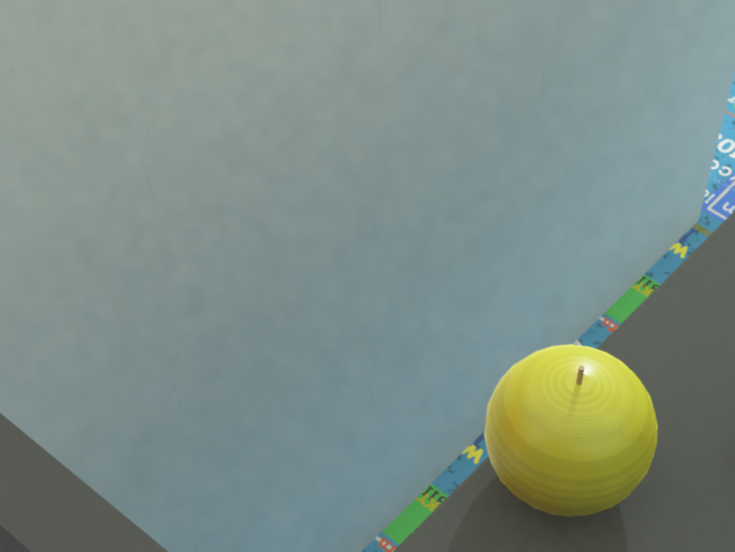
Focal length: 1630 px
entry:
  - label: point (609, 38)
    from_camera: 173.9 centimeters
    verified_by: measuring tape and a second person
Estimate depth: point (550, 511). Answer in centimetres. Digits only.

80.5

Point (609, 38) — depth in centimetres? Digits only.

173.9

